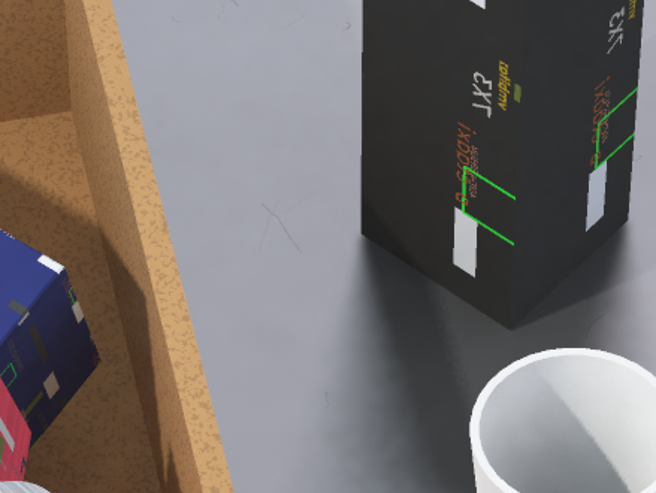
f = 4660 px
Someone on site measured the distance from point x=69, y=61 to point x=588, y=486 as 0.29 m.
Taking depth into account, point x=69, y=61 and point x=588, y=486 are 0.29 m apart.
